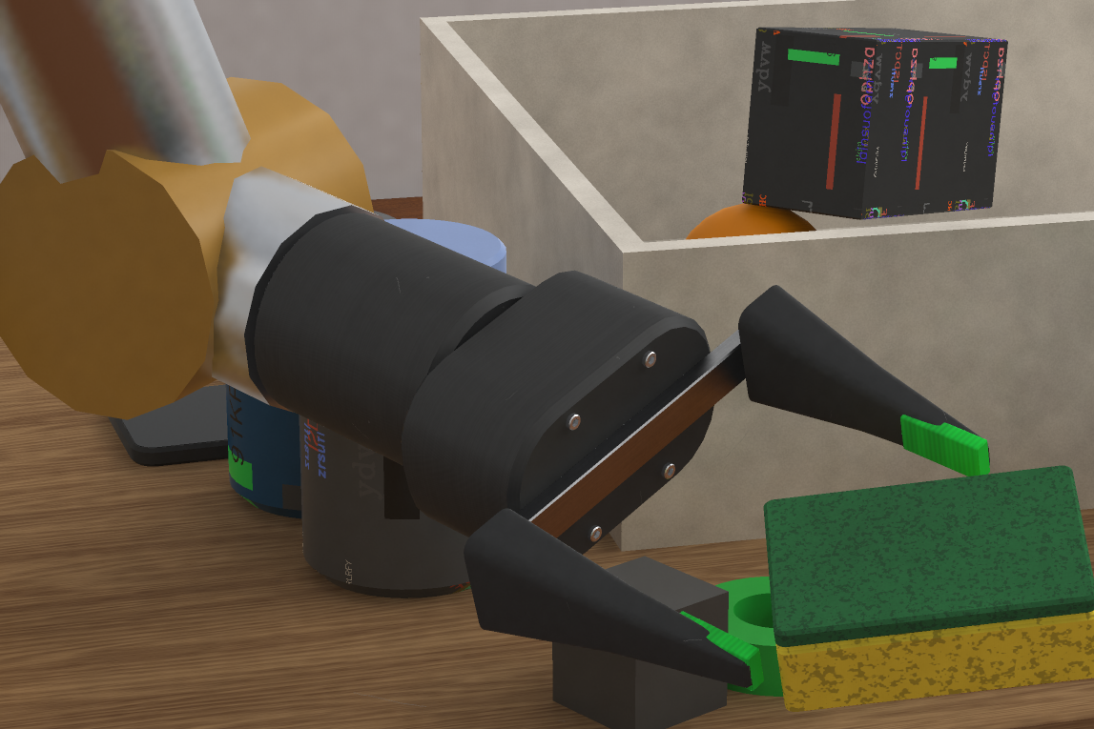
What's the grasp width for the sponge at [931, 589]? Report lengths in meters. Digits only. 0.087
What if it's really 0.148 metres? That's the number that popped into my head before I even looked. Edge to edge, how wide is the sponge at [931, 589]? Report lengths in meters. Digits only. 0.087
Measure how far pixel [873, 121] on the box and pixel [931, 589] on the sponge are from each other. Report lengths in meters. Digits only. 0.542
